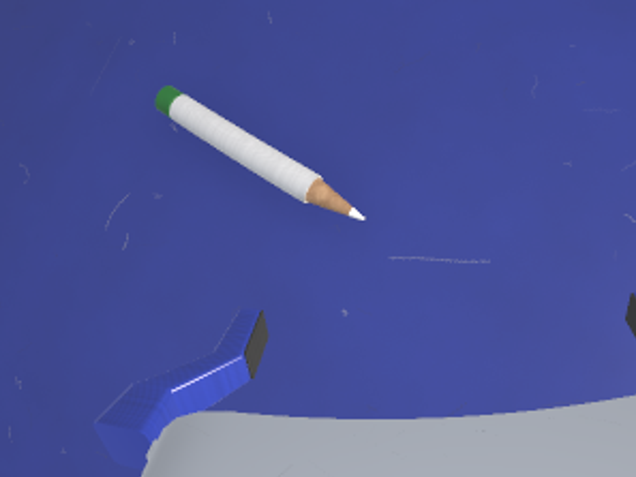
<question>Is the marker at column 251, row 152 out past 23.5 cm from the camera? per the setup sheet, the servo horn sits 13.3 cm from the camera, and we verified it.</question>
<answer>No.</answer>
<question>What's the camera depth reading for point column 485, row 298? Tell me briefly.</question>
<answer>Maybe 17.6 cm.</answer>
